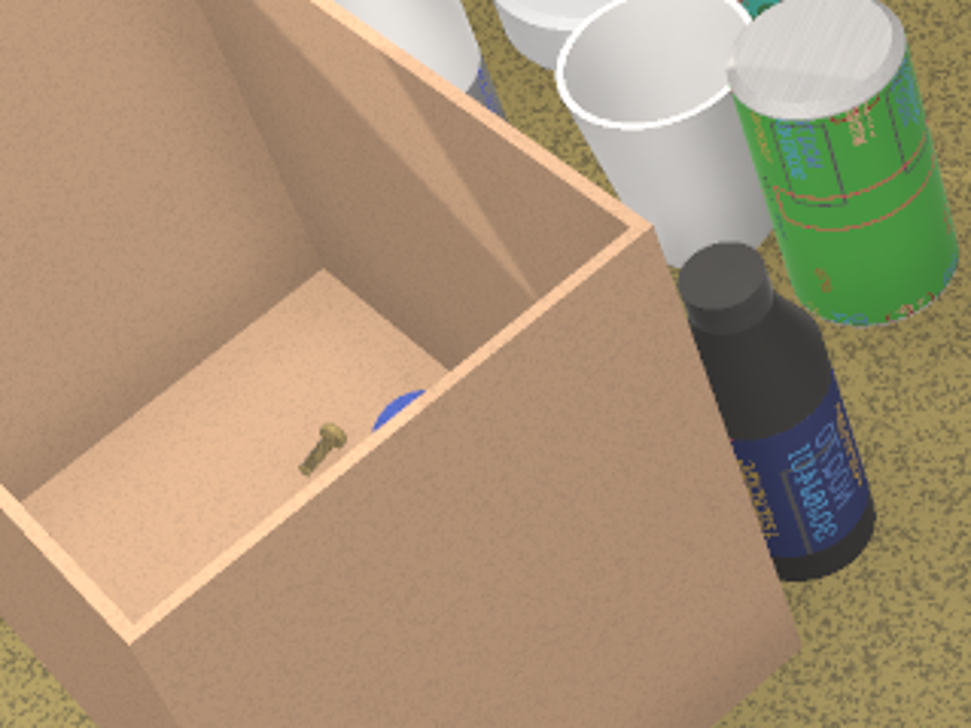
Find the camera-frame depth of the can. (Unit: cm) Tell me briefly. Depth: 104.8 centimeters.
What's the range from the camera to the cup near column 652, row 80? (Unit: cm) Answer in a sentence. It's 117 centimeters away.
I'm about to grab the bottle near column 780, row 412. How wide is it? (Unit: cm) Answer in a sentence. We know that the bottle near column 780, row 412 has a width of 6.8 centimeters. The stated value is 6.8 centimeters.
